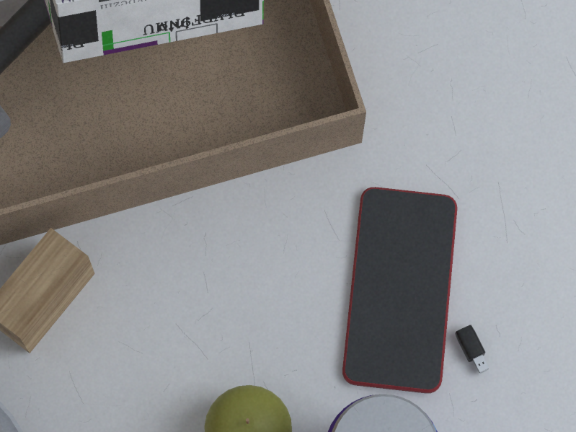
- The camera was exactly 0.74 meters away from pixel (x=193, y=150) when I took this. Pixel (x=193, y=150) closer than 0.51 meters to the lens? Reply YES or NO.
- NO
